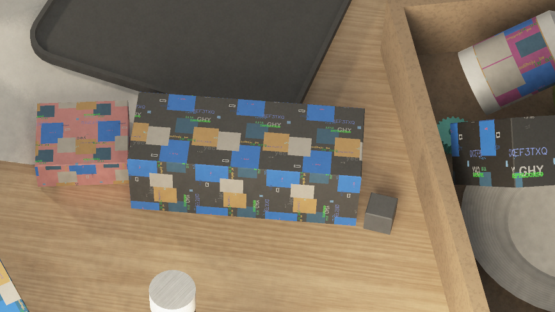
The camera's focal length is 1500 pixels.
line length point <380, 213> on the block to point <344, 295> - 8 centimetres
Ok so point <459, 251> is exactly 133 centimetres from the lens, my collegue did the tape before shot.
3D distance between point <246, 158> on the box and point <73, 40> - 29 centimetres
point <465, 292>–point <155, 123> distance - 33 centimetres
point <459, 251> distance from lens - 133 centimetres
